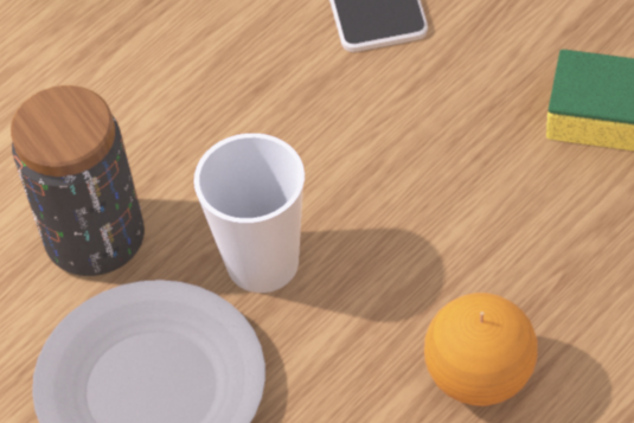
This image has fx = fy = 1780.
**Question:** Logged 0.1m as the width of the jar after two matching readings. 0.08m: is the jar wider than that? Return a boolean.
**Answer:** true

